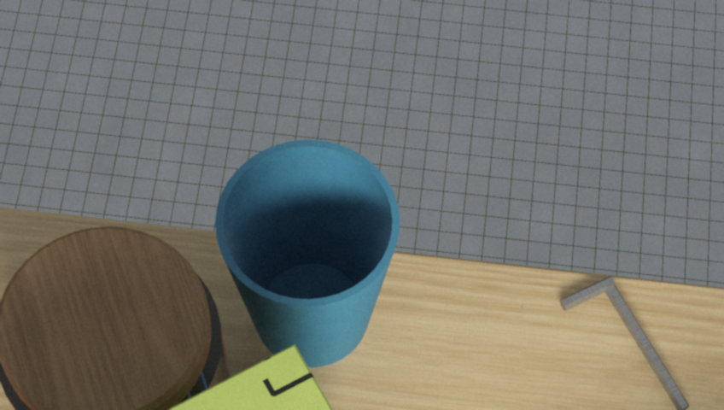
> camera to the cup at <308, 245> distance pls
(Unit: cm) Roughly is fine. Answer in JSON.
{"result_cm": 75}
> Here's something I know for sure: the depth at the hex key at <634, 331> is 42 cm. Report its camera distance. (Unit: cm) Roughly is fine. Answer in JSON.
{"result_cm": 42}
